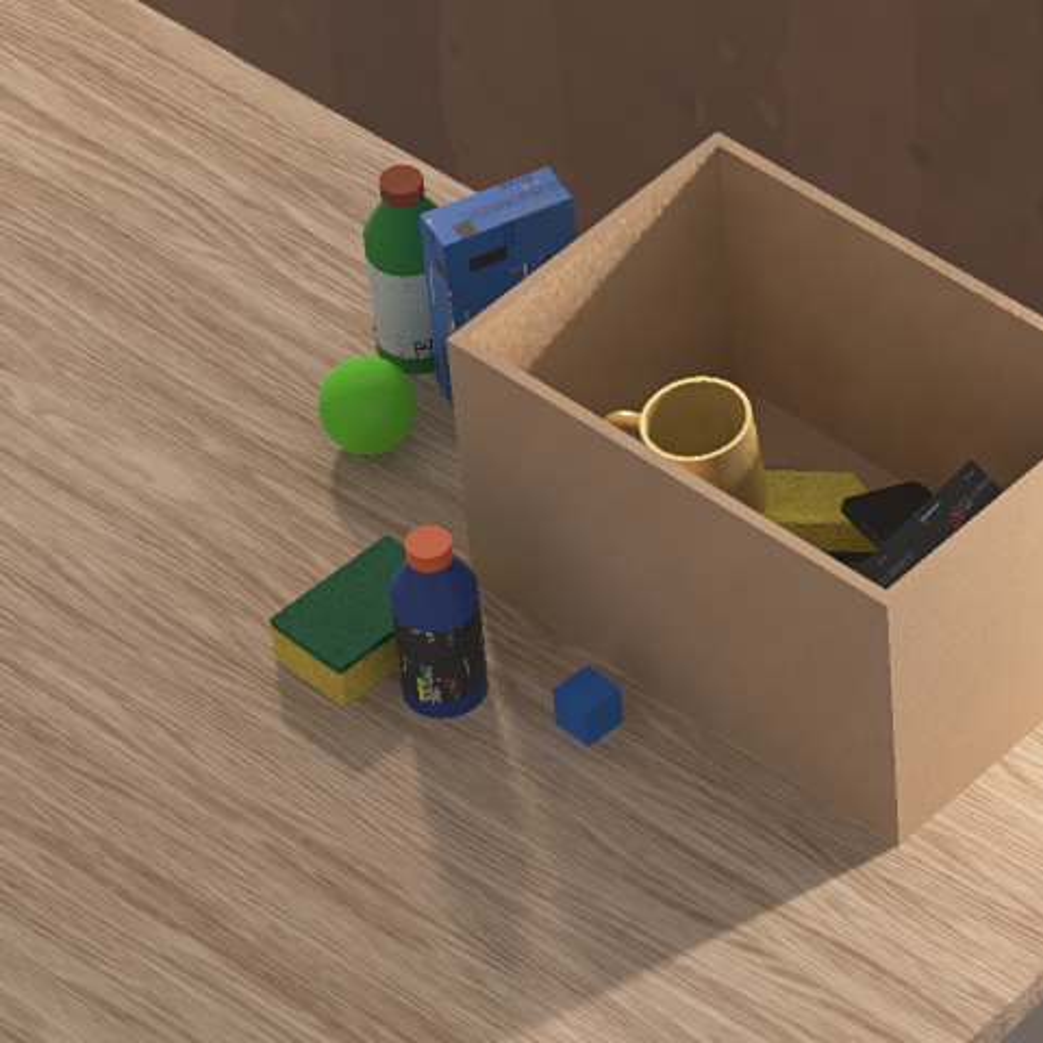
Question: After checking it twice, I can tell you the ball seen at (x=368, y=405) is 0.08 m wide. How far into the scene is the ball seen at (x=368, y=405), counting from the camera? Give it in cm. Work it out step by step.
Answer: Actual span = 8.0 cm (your figure)
Edge pixels: (318, 405), (416, 405)
Span in pixels = 416 − 318 = 98 px
Focal length ≈ 6870 px
Depth = focal length × actual span / span in pixels = 6870 × 8.0 / 98 = 560.8 cm
